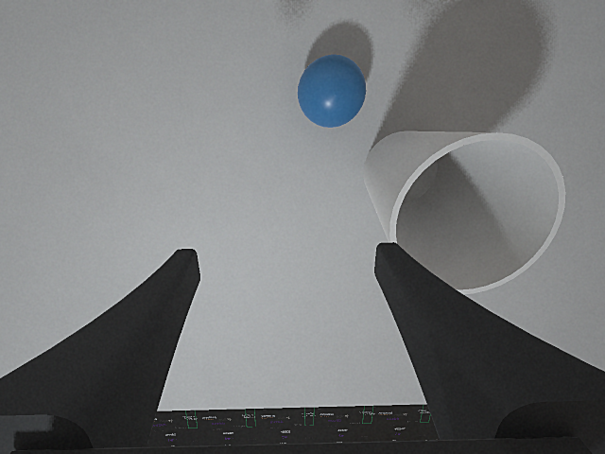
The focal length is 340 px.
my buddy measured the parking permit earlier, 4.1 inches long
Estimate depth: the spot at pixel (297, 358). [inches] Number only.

12.9

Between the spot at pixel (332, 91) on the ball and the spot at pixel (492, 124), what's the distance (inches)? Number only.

5.2

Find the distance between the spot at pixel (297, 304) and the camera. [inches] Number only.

12

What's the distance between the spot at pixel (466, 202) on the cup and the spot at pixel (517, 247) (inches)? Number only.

2

